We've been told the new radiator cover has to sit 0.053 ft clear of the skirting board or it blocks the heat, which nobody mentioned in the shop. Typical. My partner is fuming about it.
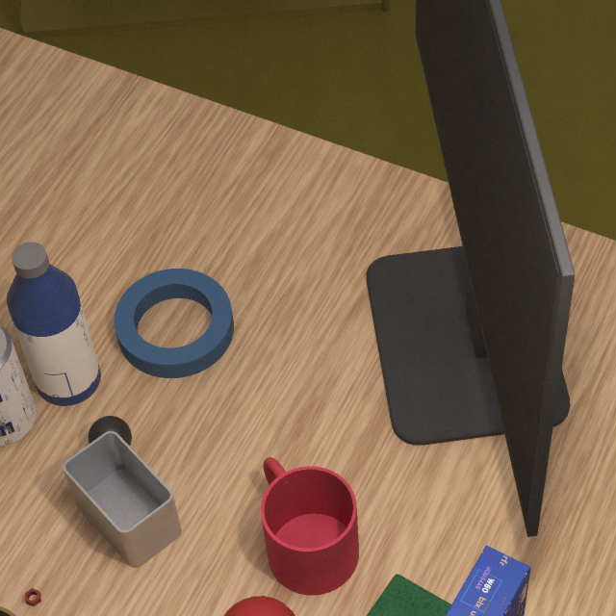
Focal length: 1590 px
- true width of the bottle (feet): 0.2
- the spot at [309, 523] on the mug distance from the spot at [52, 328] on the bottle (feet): 0.9
